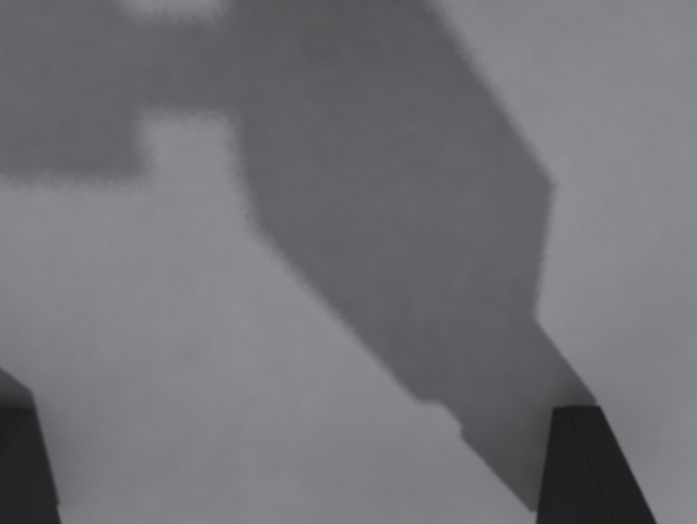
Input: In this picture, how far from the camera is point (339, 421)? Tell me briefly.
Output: Measured from the camera, point (339, 421) is 10.5 cm away.
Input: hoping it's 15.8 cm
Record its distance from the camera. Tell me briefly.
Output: Point (339, 421) sits 10.5 cm from the camera.
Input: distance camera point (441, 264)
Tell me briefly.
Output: The distance from the camera to point (441, 264) is 9.1 cm.
